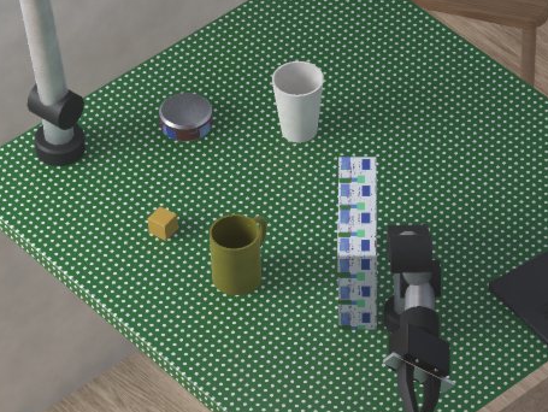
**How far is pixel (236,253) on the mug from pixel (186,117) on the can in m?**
0.37 m

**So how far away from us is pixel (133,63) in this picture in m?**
5.31 m

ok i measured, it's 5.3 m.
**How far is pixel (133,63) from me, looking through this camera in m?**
5.3 m

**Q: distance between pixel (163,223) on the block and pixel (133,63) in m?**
0.67 m

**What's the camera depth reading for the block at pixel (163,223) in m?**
4.69 m

